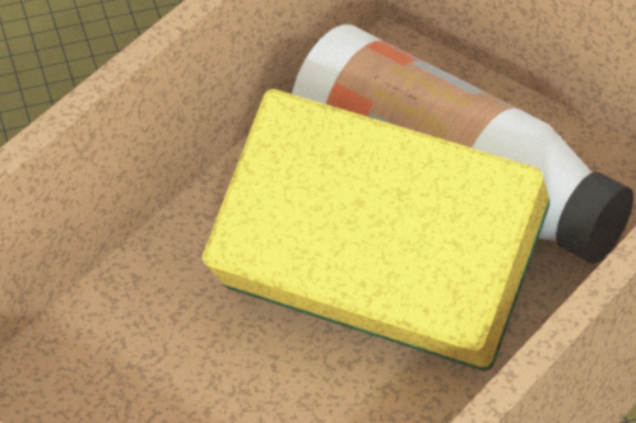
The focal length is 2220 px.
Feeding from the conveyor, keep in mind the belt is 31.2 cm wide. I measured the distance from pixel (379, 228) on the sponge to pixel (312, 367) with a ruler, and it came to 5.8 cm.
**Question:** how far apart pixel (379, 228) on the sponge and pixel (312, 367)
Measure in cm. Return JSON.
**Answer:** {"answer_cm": 5.8}

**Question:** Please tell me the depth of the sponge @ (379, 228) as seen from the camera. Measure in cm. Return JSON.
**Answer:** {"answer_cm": 74.8}

